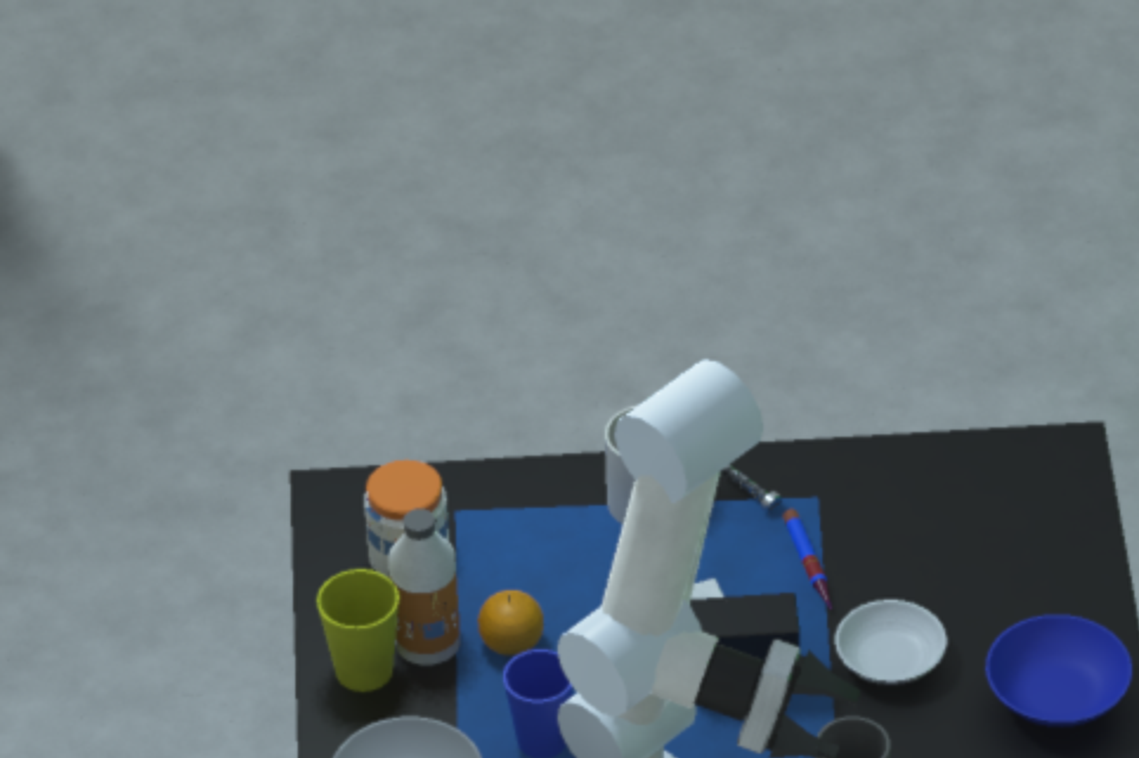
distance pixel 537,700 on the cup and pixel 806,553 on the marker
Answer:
0.38 metres.
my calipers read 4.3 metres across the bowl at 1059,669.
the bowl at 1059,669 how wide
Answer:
It looks closer to 0.14 metres, so I'd double-check that 4.3 metres.
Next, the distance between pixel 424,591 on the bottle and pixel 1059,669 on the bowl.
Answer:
0.63 metres.
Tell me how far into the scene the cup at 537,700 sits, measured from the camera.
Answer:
5.21 metres.
